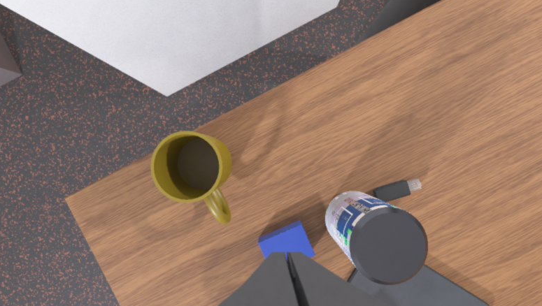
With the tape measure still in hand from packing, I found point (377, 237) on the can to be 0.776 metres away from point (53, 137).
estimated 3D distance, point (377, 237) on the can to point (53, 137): 0.776 metres
